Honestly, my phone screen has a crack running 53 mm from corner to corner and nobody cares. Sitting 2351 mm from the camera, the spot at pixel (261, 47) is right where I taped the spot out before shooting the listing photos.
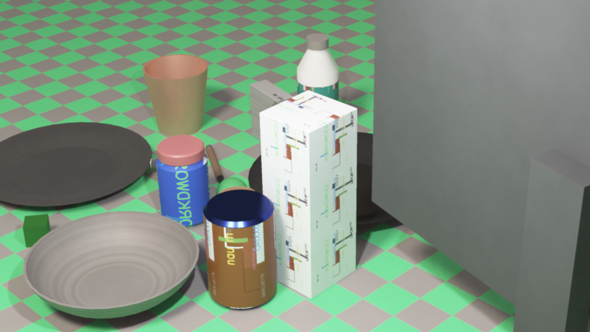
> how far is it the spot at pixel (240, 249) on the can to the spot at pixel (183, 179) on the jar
Approximately 248 mm.
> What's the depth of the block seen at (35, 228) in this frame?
Approximately 1619 mm.
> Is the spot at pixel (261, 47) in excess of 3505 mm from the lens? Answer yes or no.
No.
